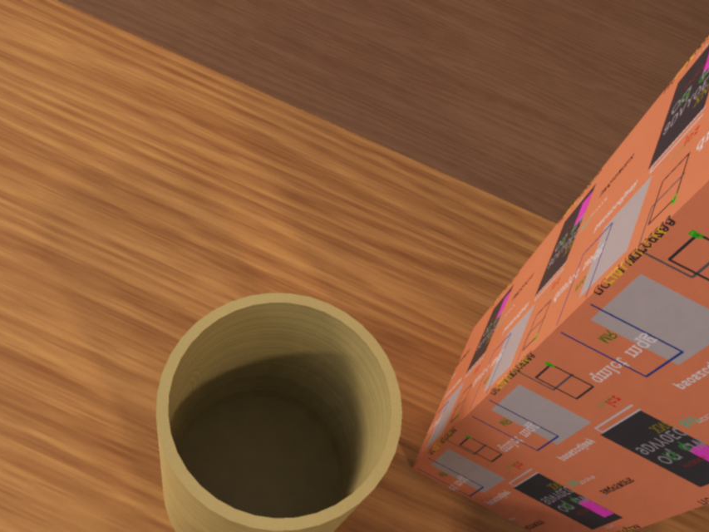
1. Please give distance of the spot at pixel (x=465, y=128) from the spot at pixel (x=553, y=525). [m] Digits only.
1.083
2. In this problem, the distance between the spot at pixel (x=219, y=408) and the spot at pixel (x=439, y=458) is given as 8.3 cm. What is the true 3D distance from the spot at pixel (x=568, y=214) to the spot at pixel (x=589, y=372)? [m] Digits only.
0.068
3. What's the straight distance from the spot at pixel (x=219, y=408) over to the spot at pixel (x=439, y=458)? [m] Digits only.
0.083
